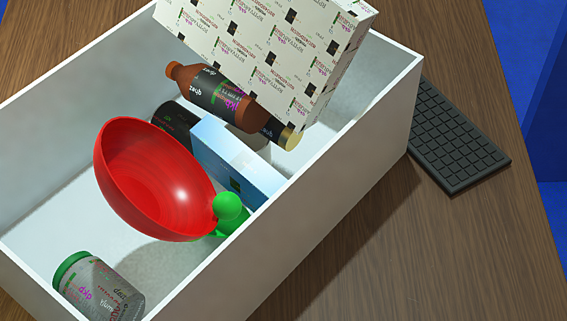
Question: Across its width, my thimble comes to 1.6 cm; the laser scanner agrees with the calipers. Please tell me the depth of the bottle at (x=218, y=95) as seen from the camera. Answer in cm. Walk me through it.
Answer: Actual size ≈ 6.0 cm
Edge pixels: (207, 111), (226, 77)
Size in the image = √((226 − 207)² + (111 − 77)²) = 39 px
Focal length ≈ 740 px
Depth = focal length × actual size / size in the image = 740 × 6.0 / 39 = 113.8 cm
